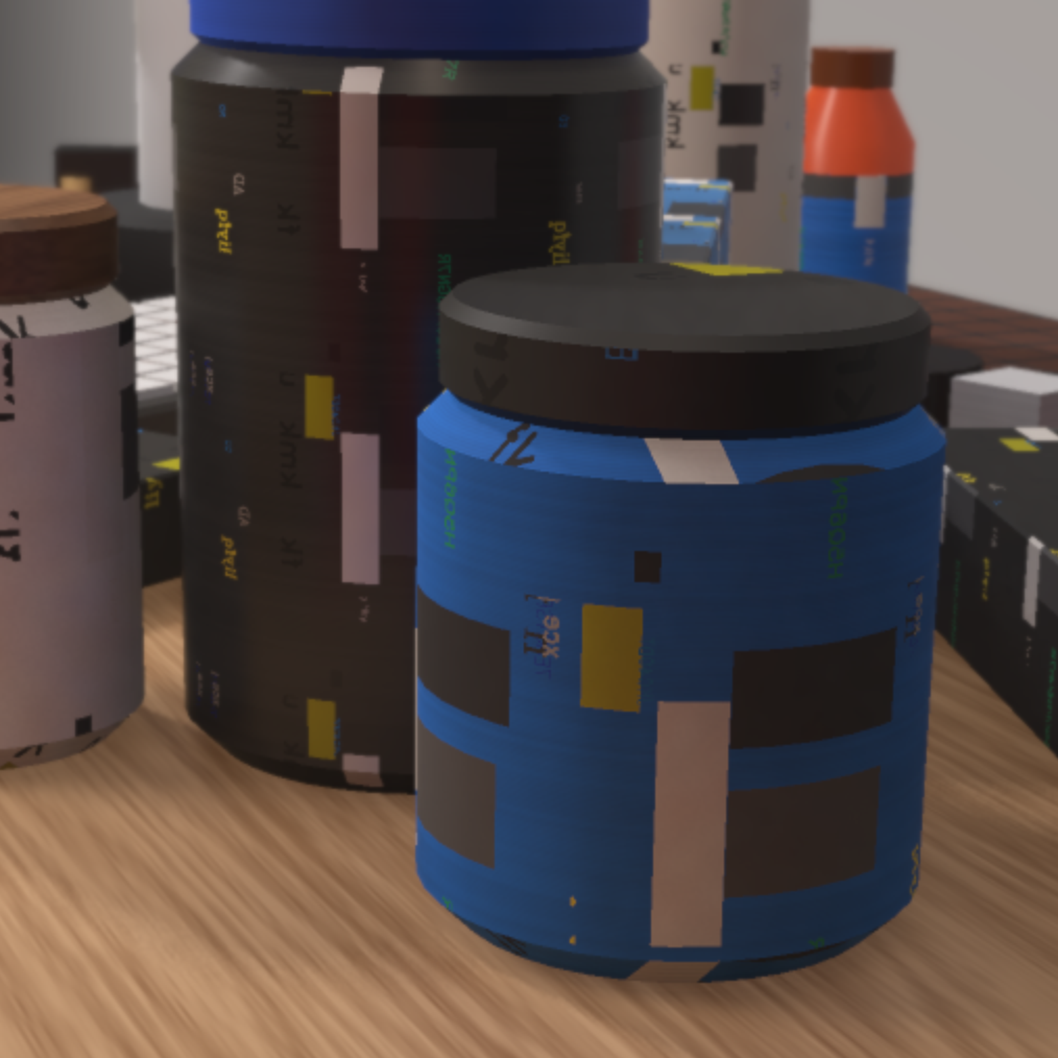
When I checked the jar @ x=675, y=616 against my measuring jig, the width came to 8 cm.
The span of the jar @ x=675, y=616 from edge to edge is 8 cm.
